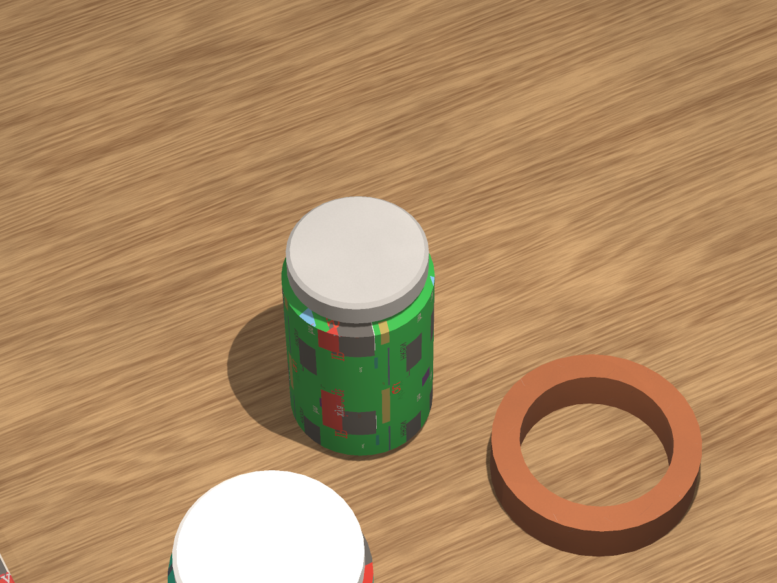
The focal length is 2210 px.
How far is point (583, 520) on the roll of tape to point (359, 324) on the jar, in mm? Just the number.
148

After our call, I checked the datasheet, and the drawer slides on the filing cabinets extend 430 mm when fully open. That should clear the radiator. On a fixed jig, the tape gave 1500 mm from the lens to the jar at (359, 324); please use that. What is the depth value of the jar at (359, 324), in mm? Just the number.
1500

